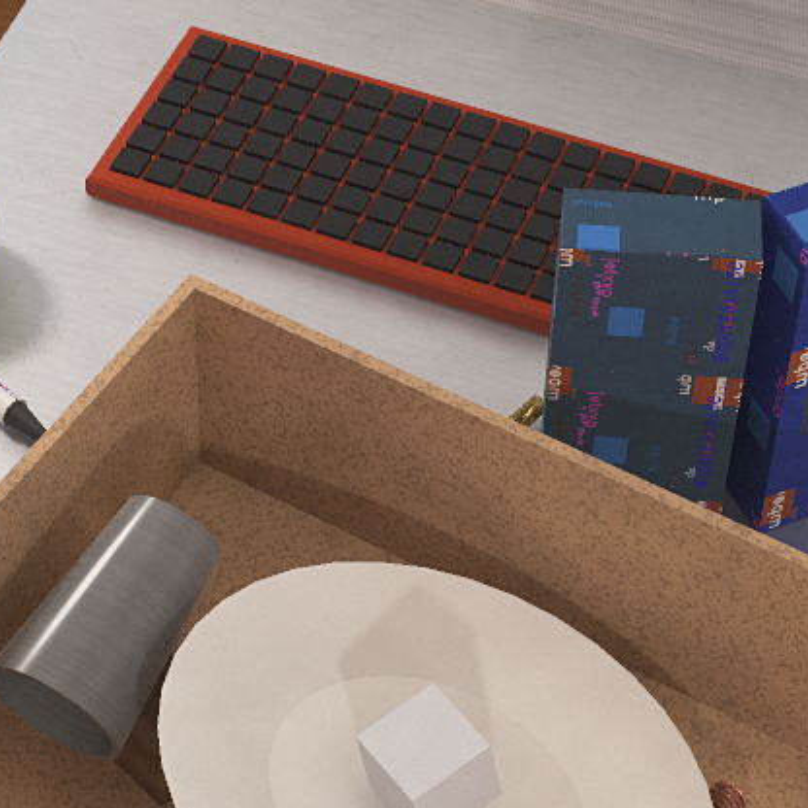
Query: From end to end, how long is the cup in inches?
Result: 4.4
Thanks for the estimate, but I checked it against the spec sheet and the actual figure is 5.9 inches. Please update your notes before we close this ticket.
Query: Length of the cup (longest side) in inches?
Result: 5.9
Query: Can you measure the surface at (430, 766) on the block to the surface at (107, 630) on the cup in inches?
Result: 7.8
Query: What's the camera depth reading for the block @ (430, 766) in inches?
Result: 62.9
